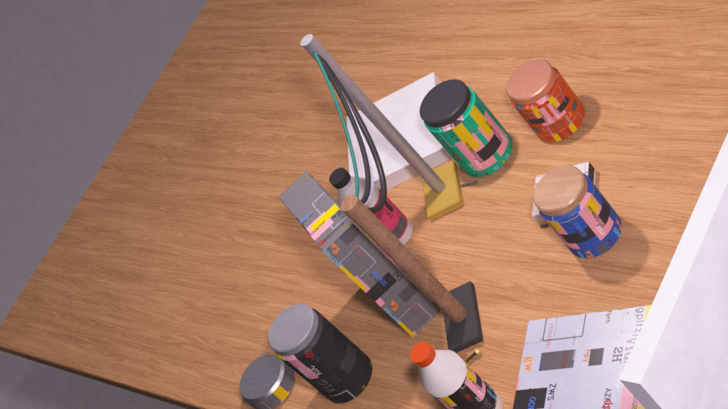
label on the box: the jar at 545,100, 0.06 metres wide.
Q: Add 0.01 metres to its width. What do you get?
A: 0.07 metres.
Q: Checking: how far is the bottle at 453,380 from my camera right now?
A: 1.27 metres.
